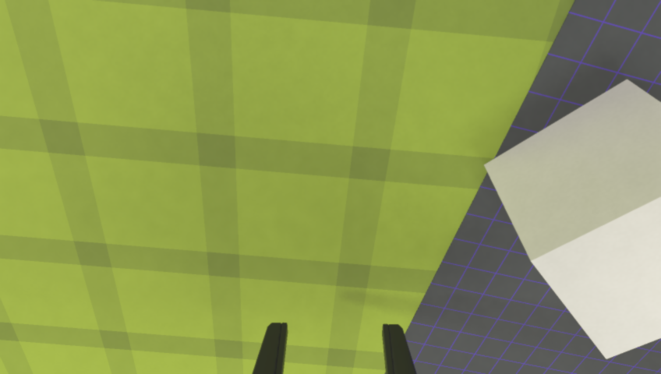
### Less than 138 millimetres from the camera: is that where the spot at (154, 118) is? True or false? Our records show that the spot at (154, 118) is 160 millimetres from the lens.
False

